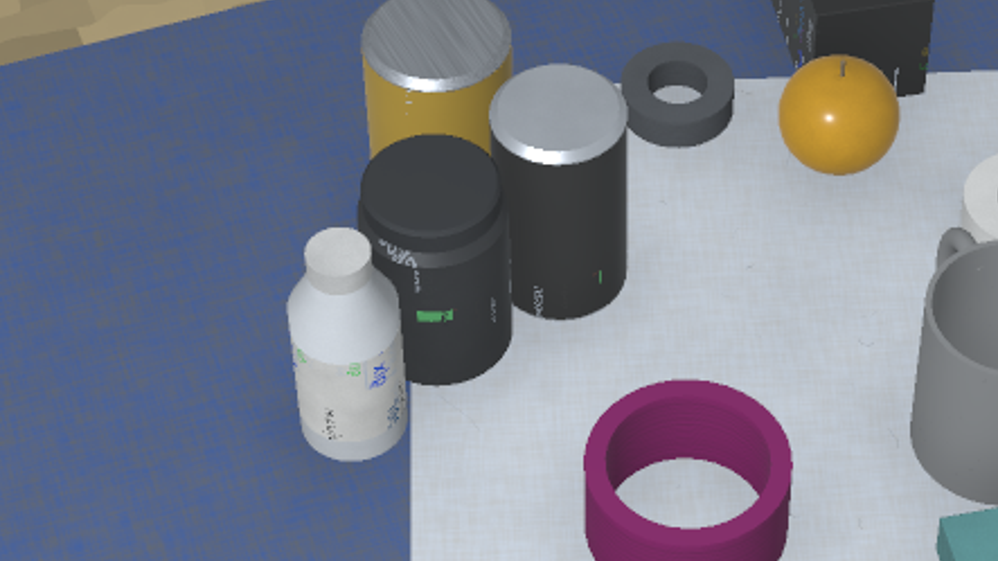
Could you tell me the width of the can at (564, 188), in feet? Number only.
0.2

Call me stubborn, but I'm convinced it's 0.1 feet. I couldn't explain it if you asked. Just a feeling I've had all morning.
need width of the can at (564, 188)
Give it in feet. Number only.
0.2

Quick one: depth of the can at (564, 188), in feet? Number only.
4.6

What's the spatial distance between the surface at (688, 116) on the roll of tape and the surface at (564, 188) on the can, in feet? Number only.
0.5

